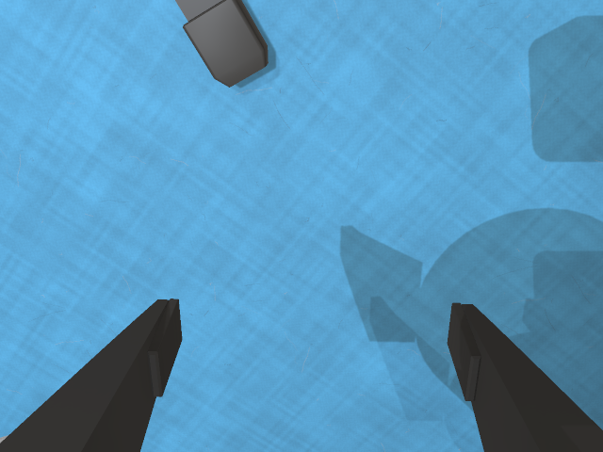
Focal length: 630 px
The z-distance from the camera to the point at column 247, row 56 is 246 mm.
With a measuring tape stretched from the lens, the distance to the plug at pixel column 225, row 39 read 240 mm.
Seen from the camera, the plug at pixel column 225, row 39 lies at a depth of 240 mm.
